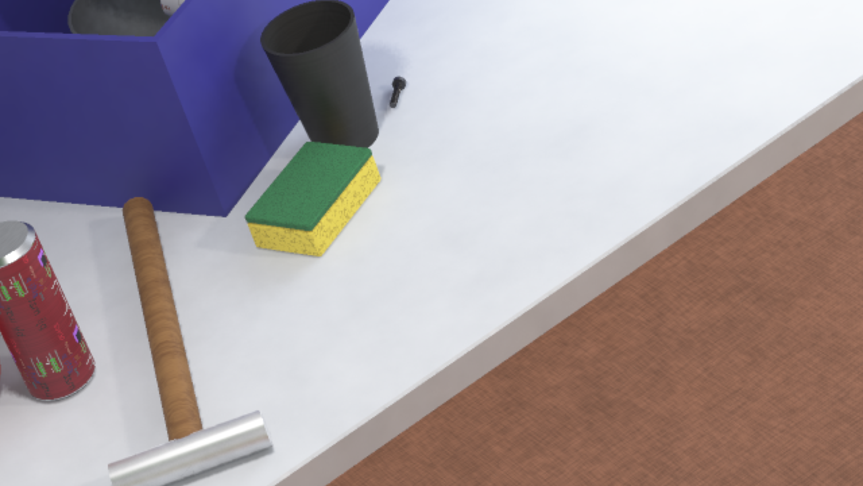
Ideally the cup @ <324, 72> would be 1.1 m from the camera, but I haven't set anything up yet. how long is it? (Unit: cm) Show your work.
Distance: about 178.9 cm
Endpoints: (302, 3), (332, 144)
Span in the image = sqrt((332 - 302)^2 + (144 - 3)^2) = 144 px
Focal length: about 2250 px
Actual span = distance * span in the image / focal length = 178.9 * 144 / 2250 = 11.4 cm
